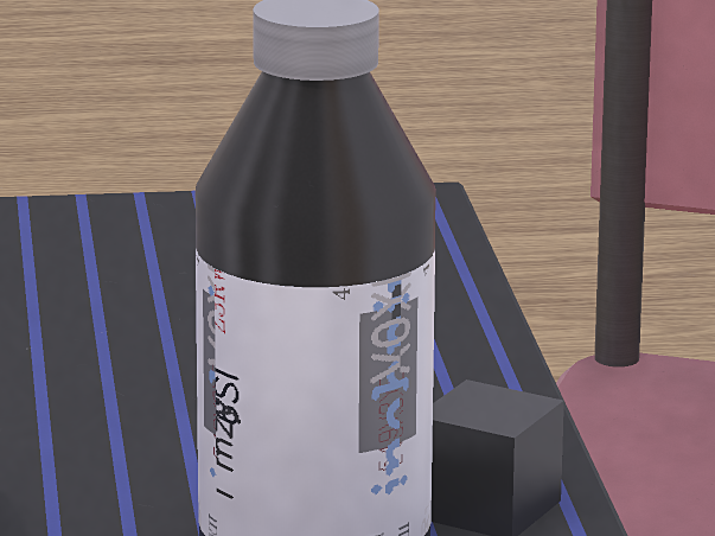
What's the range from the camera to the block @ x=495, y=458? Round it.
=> The distance between the lens and the block @ x=495, y=458 is 87 centimeters.
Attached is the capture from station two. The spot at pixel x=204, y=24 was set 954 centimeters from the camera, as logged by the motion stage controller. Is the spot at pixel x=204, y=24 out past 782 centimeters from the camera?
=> Yes
